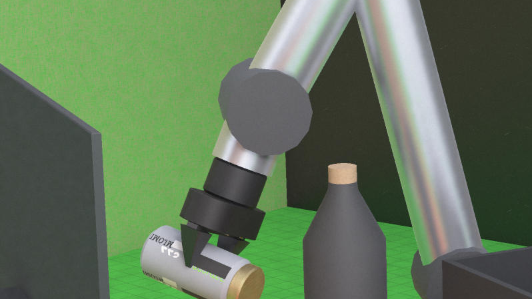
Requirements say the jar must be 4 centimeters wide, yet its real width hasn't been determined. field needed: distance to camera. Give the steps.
True span ≈ 6.0 cm
Edges: (191, 295), (213, 245)
Apparent span = √((213 - 191)² + (295 - 245)²) = 55 px
Focal length ≈ 2330 px
Depth = focal length × true span / apparent span = 2330 × 6.0 / 55 = 254.2 cm
